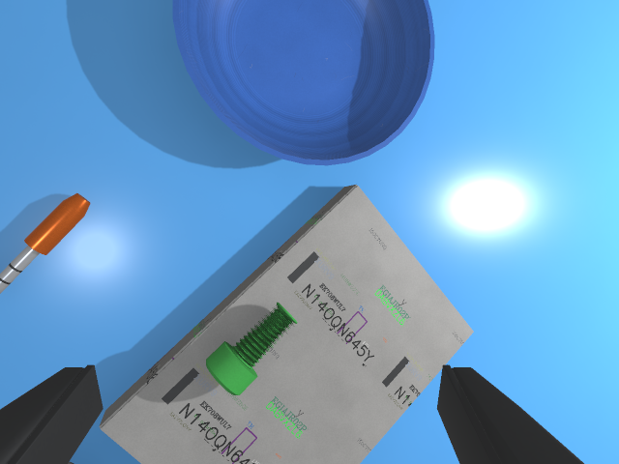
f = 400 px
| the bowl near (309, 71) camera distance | 241 millimeters. |
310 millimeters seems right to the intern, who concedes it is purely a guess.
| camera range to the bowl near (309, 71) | 241 millimeters. |
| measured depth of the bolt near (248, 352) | 200 millimeters. |
